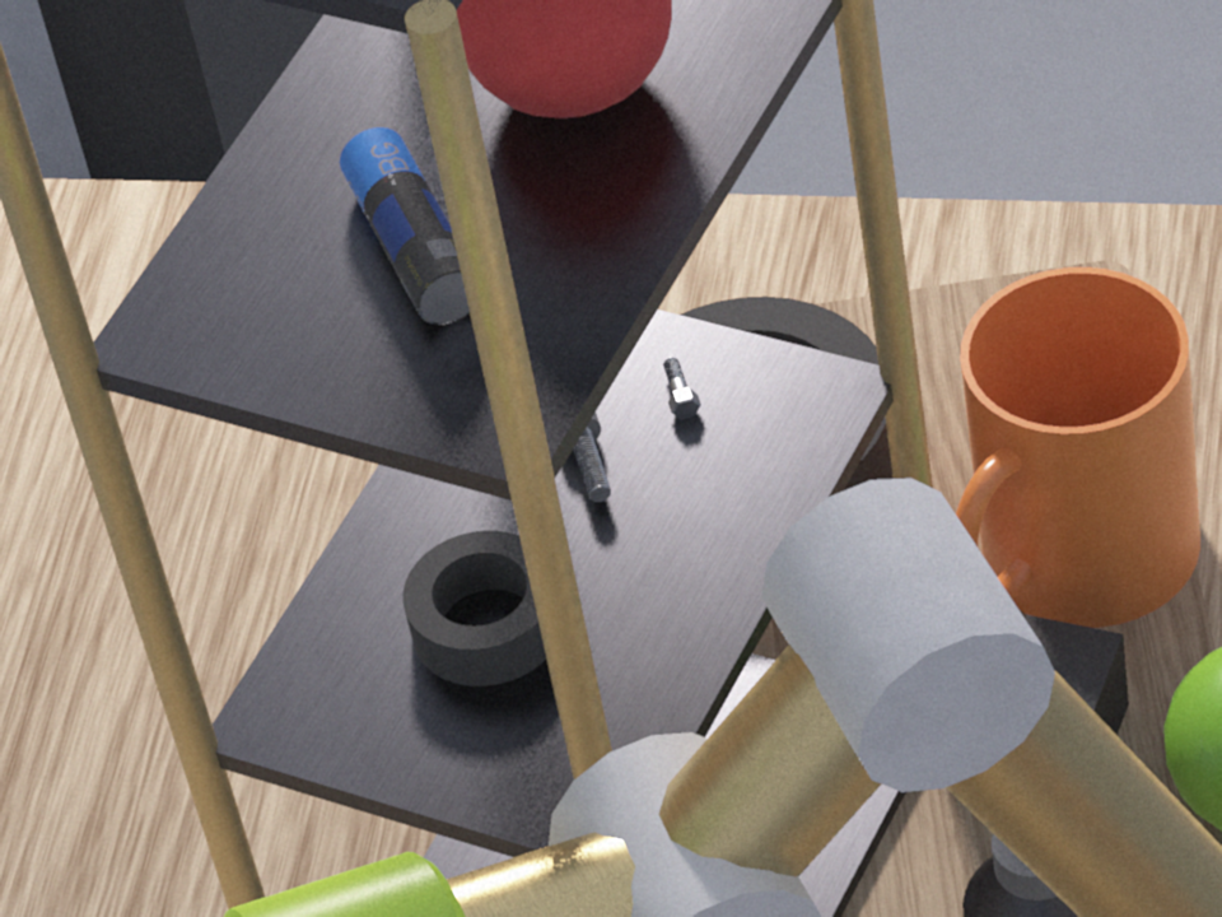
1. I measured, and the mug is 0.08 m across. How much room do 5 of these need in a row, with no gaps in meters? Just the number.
0.4
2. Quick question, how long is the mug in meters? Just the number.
0.13
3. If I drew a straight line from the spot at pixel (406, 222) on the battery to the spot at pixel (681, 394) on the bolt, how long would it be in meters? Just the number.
0.22
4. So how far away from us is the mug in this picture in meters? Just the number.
1.67
